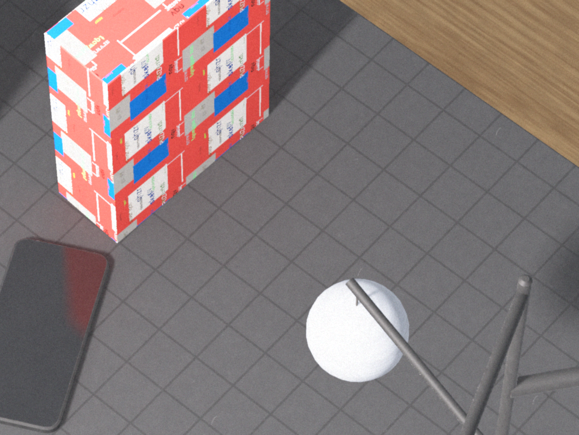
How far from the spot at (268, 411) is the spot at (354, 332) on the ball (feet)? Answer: approximately 1 foot
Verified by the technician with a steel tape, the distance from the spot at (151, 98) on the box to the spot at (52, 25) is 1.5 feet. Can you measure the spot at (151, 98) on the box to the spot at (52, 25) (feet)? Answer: 1.5 feet
